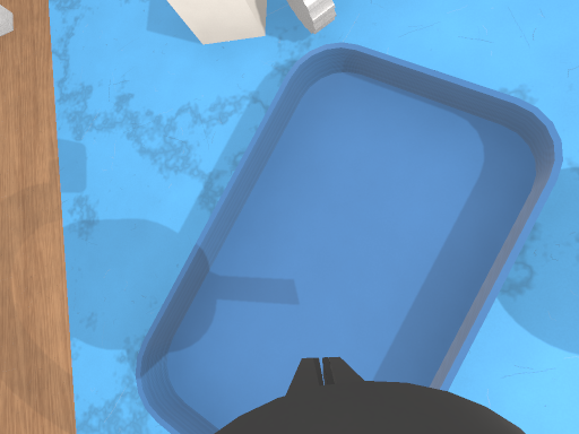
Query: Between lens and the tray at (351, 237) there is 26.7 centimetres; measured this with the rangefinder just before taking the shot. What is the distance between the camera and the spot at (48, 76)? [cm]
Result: About 186.2 centimetres
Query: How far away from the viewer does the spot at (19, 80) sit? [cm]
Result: About 191 centimetres
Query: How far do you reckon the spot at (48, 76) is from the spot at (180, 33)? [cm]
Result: About 192.7 centimetres
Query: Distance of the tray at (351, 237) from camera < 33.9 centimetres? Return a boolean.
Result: True
